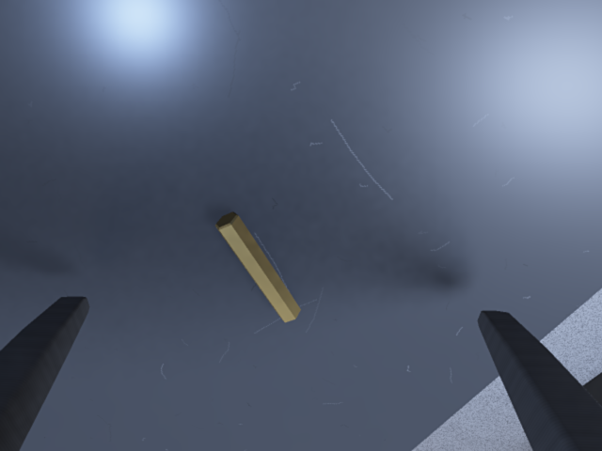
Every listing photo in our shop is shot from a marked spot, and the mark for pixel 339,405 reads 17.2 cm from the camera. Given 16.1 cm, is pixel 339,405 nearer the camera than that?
nope
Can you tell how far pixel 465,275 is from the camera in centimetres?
It's 13.4 cm away.
